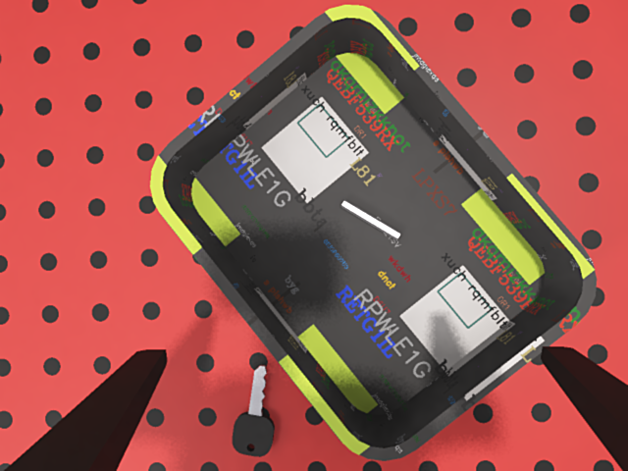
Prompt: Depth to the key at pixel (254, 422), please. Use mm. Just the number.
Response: 236

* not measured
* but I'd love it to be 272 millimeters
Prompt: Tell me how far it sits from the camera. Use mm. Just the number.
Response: 236

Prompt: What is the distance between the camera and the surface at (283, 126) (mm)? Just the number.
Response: 238

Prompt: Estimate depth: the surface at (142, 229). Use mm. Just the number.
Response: 246

